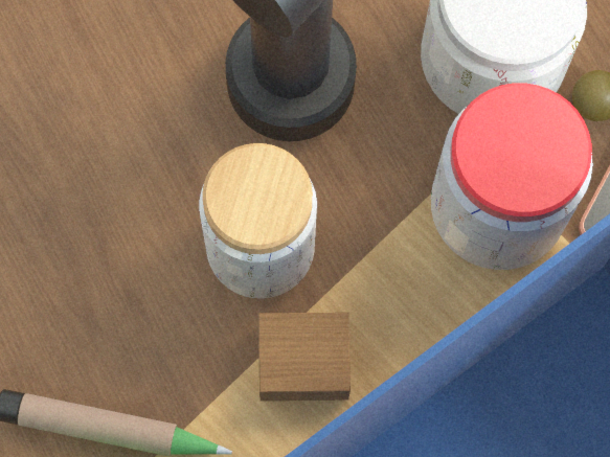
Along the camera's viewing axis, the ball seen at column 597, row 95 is 106 centimetres out.
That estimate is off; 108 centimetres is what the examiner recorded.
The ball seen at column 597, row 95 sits 108 centimetres from the camera.
